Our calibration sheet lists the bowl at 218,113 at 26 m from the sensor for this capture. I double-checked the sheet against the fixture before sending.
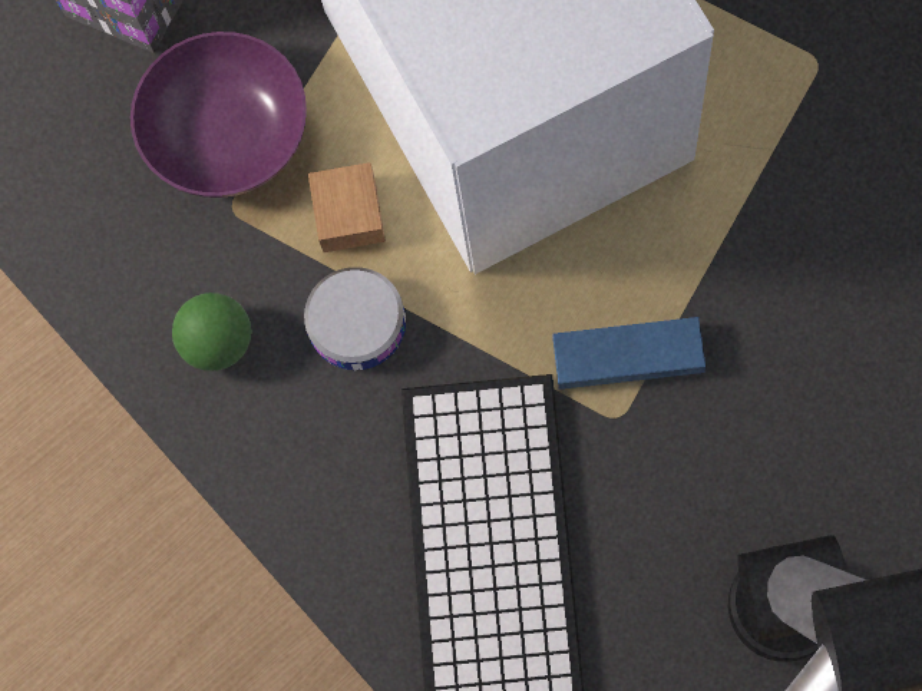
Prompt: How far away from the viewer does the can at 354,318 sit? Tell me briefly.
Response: Approximately 1.73 m.

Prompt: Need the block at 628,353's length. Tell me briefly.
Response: About 0.13 m.

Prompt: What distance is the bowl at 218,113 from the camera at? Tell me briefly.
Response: It looks closer to 1.82 m, so I'd double-check that 26 m.

